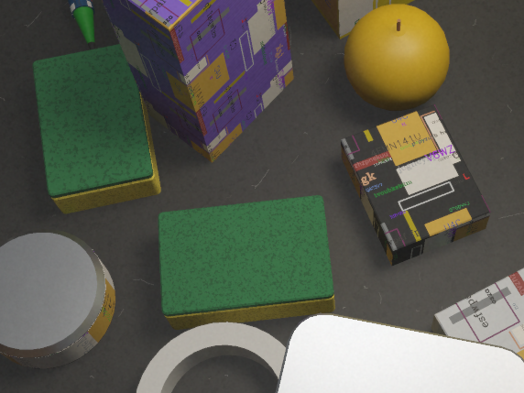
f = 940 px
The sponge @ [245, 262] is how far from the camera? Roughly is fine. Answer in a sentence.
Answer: The camera is 59cm from the sponge @ [245, 262].
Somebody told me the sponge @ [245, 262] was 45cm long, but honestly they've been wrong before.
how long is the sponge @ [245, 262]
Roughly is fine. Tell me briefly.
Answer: 11cm, roughly.
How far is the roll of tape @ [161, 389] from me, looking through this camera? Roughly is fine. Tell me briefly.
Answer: Roughly 57cm from the viewpoint.
